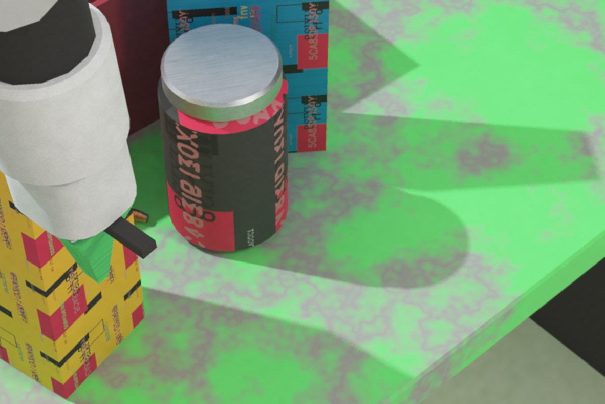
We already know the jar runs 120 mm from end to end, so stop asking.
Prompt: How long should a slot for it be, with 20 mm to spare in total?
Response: 140 mm

